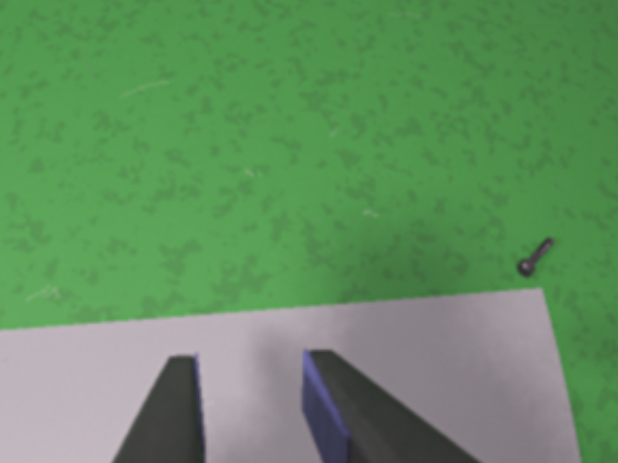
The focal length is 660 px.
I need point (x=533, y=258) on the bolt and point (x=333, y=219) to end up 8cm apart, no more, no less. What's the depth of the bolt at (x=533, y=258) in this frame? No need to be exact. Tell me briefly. The depth is 27cm.
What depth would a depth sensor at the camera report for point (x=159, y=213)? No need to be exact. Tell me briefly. 26cm, roughly.
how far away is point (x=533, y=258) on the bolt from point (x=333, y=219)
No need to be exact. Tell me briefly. Looks like 9cm.
